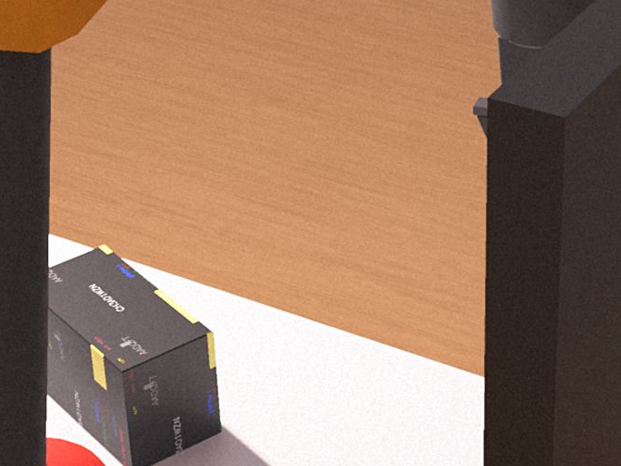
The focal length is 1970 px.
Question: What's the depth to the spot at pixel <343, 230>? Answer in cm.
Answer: approximately 281.4 cm

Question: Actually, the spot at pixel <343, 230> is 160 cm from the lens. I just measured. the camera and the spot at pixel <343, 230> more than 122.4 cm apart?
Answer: yes

